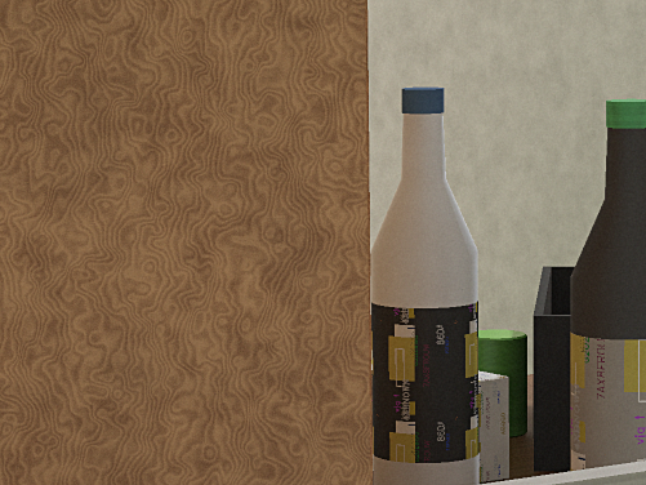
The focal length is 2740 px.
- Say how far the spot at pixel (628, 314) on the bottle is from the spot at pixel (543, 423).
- approximately 0.34m
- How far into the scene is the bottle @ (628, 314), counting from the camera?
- approximately 1.75m
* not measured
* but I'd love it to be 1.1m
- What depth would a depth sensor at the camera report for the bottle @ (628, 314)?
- approximately 1.75m
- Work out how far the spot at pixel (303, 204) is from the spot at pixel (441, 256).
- approximately 0.32m
